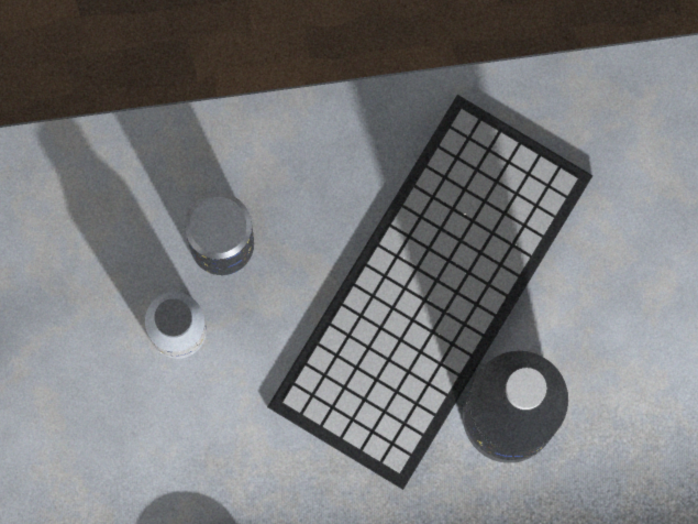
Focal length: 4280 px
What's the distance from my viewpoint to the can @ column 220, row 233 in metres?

Roughly 3.4 meters from the viewpoint.

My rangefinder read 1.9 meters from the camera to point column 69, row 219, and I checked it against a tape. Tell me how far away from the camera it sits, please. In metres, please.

The camera is 1.9 meters from point column 69, row 219.

